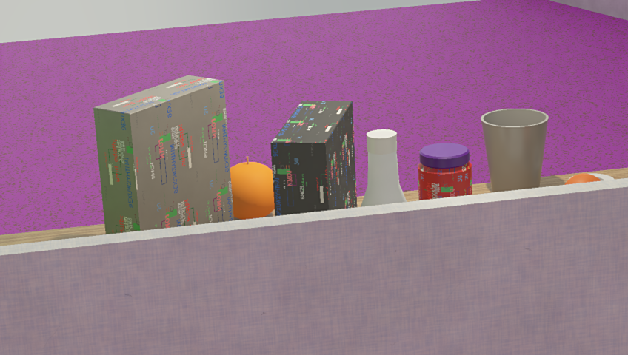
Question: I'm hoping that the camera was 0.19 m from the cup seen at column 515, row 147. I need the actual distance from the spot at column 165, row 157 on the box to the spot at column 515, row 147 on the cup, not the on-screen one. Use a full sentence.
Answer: The distance from the spot at column 165, row 157 on the box to the spot at column 515, row 147 on the cup is 0.47 m.

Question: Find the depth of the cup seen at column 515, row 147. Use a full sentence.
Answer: Along the camera's viewing axis, the cup seen at column 515, row 147 is 2.07 m out.

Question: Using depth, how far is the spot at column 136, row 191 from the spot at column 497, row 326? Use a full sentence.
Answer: The straight-line distance between the spot at column 136, row 191 and the spot at column 497, row 326 is 0.69 m.

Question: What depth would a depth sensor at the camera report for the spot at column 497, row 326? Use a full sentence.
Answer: Measured from the camera, the spot at column 497, row 326 is 1.25 m away.

